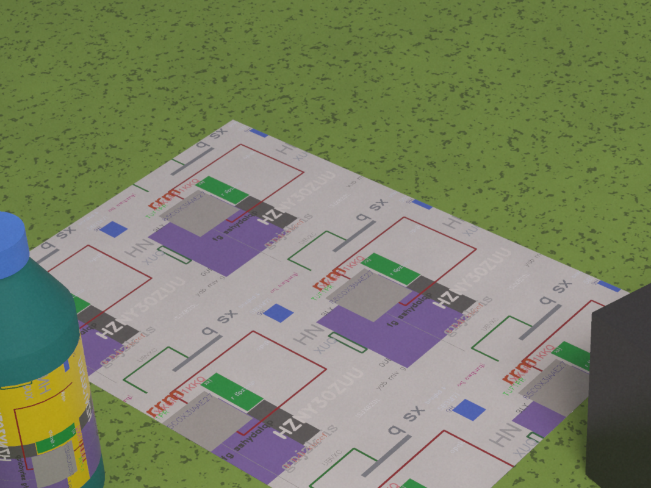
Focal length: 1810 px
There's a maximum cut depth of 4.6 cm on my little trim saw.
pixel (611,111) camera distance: 103.1 cm
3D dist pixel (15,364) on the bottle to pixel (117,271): 20.6 cm
